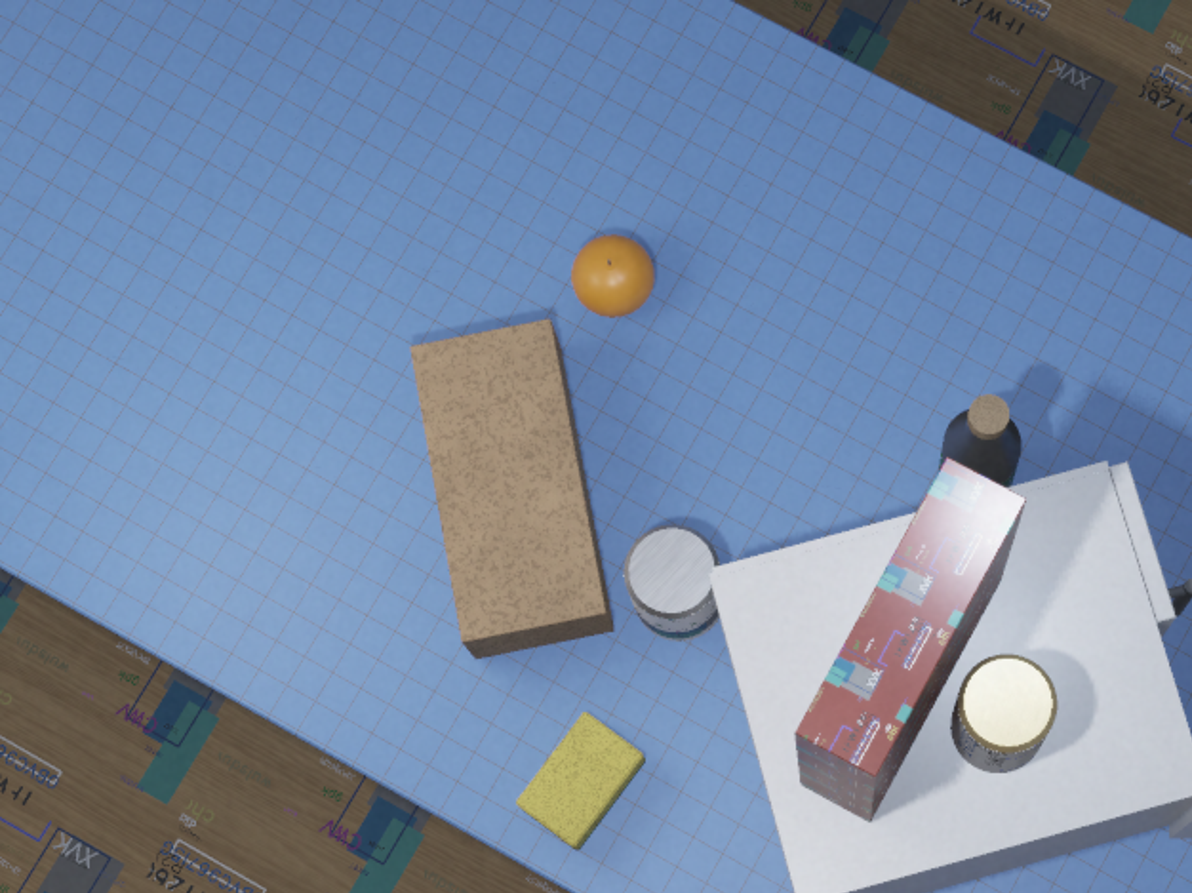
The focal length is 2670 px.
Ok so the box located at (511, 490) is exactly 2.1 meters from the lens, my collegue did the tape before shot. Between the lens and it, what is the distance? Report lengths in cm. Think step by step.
Distance = 210.0 cm (from the question)
Answer: 210.0 cm
